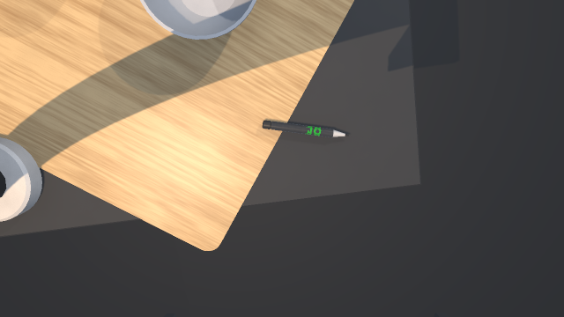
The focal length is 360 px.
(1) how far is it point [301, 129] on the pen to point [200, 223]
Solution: 15.4 cm
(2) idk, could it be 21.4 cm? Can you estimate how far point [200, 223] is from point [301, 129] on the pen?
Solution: 15.4 cm
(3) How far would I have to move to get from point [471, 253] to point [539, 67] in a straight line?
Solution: 71.4 cm
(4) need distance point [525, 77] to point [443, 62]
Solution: 29 cm
